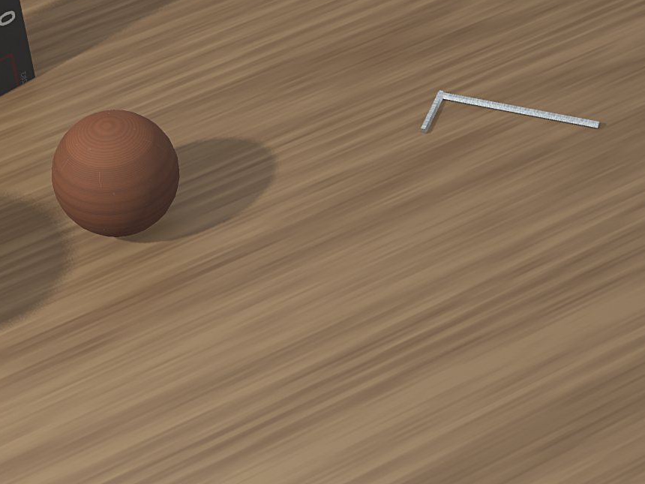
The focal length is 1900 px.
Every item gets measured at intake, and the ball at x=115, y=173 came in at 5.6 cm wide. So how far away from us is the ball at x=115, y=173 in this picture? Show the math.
Actual size ≈ 5.6 cm (from the question)
Edges: (70, 128), (160, 218)
Apparent size = √((160 - 70)² + (218 - 128)²) = 127 px
Distance = focal length · actual size / apparent size = 1900 · 5.6 / 127 = 83.8 cm
